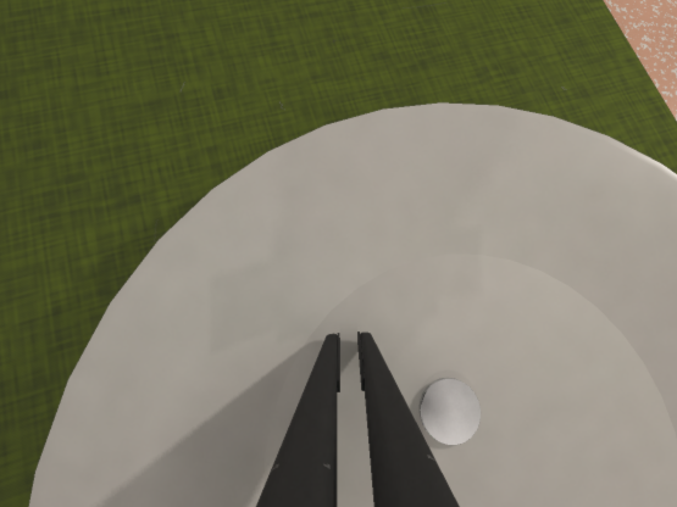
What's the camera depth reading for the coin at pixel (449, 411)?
3.4 inches

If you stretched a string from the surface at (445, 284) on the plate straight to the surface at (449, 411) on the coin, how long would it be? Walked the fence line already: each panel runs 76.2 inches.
1.6 inches

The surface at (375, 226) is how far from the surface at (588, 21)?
6.2 inches

